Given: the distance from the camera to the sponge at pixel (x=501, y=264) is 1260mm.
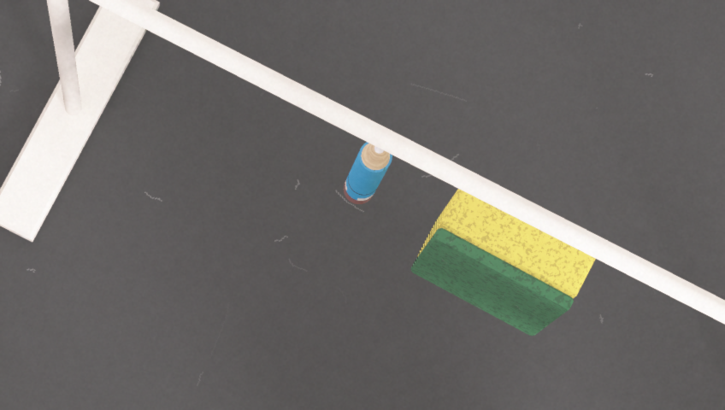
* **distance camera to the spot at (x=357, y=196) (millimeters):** 1371
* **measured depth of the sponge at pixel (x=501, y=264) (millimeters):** 1260
